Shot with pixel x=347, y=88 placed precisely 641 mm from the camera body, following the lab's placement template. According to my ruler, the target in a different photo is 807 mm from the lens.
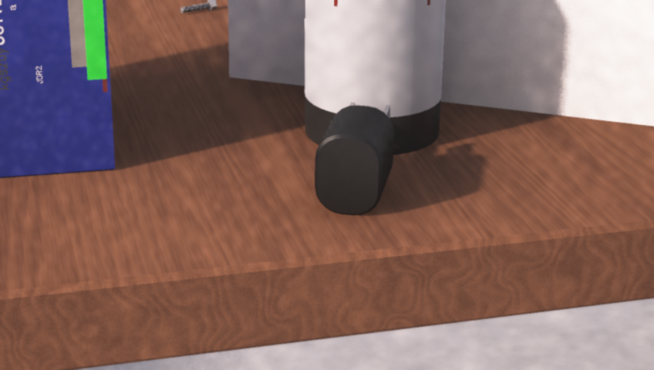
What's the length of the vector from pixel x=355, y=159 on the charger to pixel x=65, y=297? 133 mm
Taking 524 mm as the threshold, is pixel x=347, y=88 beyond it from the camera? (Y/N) Y
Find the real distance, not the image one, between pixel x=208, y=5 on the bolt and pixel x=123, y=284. 358 mm
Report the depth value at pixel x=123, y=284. 536 mm
